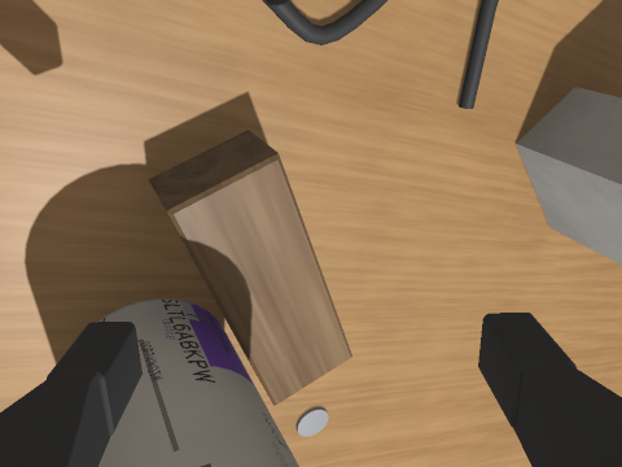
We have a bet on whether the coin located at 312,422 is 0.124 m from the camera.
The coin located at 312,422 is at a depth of 0.278 m.
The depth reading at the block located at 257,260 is 0.18 m.
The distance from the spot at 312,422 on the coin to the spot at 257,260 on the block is 0.135 m.
